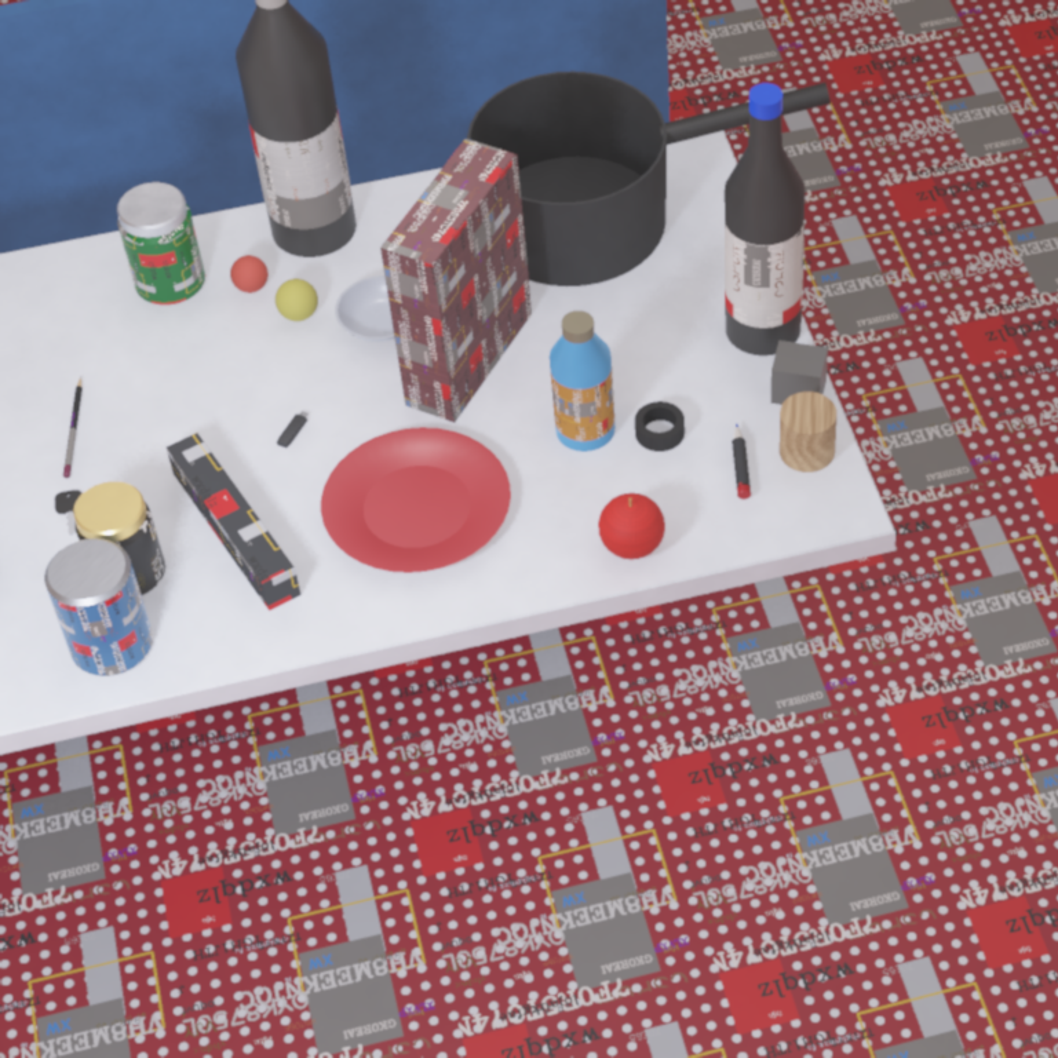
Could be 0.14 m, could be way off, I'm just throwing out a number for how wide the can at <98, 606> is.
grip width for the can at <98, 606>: 0.07 m
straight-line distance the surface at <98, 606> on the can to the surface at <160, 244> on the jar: 0.46 m
